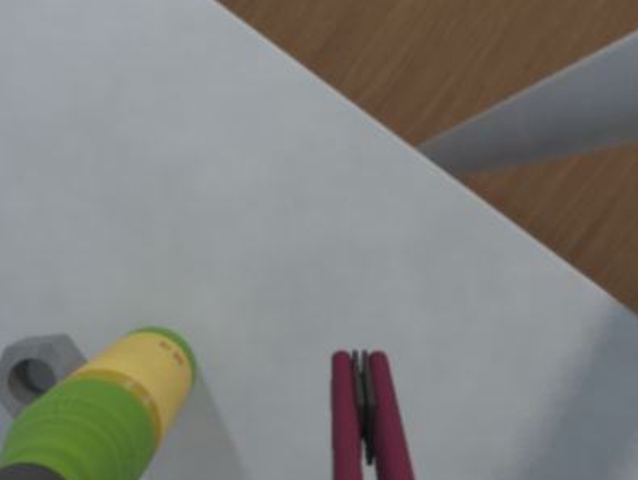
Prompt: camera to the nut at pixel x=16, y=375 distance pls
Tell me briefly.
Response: The z-distance from the camera to the nut at pixel x=16, y=375 is 274 millimeters.

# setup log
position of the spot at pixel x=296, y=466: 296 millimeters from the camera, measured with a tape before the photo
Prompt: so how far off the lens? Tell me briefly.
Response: The distance from the camera to the spot at pixel x=296, y=466 is 296 millimeters.

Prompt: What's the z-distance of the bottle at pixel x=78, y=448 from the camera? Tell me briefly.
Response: The bottle at pixel x=78, y=448 has a depth from the camera of 164 millimeters.

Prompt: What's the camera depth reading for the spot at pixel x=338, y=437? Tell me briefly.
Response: The range from the camera to the spot at pixel x=338, y=437 is 102 millimeters.

